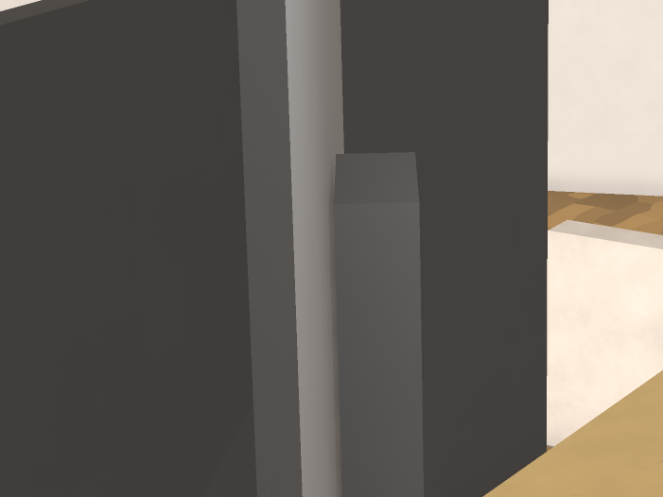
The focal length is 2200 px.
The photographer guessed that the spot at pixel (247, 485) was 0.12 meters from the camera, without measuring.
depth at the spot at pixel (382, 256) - 0.647 meters
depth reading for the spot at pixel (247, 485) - 1.158 meters
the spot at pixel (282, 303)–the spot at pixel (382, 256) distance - 0.271 meters
